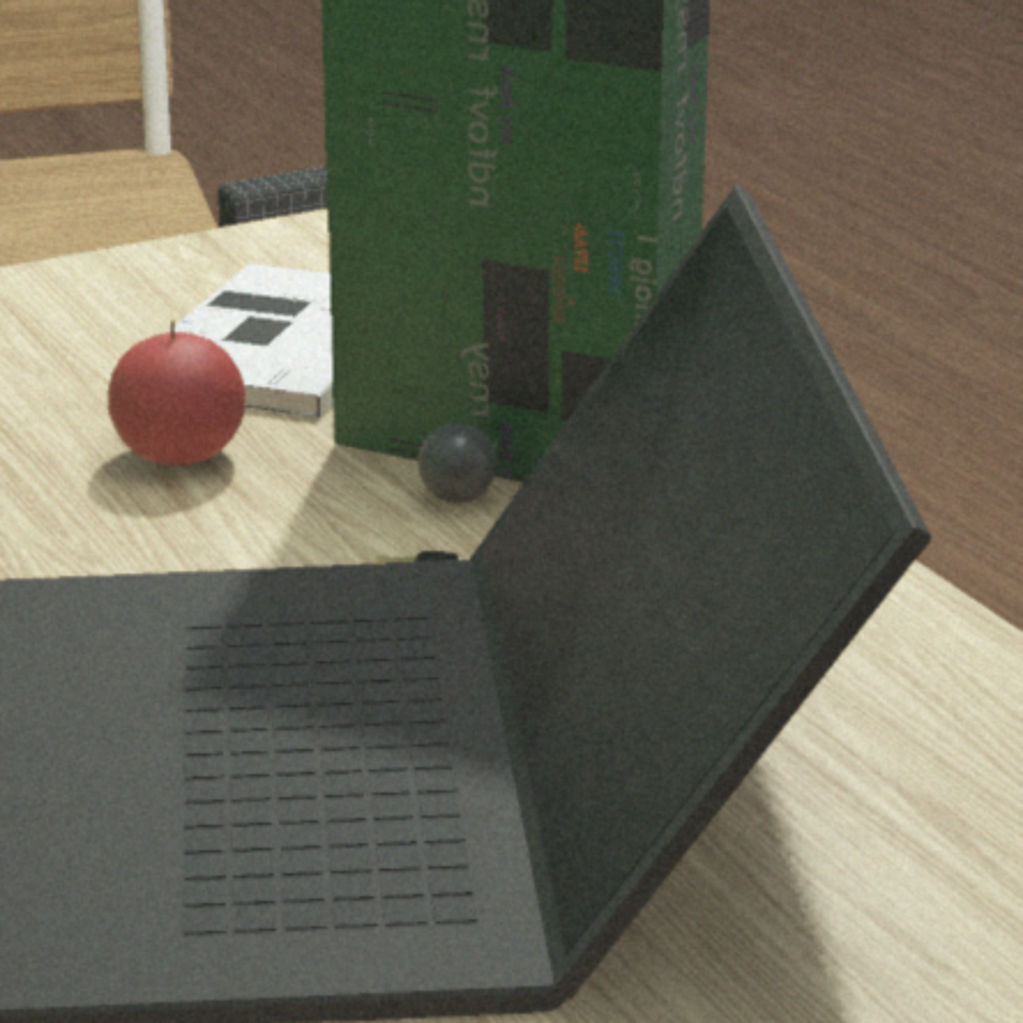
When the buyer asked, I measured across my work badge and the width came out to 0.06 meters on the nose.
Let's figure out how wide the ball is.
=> Just about 0.04 meters.
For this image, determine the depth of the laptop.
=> Roughly 1.22 meters.
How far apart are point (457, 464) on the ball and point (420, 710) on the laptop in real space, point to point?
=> Estimated: 0.22 meters.
